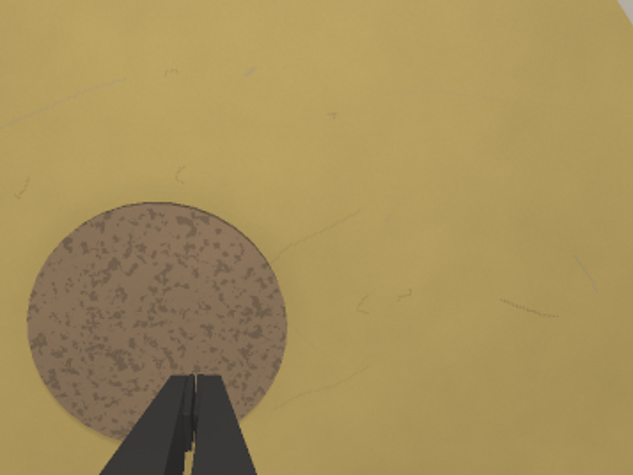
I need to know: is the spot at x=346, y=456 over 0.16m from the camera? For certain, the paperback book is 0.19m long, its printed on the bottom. yep
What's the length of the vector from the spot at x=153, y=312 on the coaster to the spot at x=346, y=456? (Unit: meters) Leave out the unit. 0.09
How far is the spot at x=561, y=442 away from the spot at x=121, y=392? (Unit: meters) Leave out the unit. 0.16
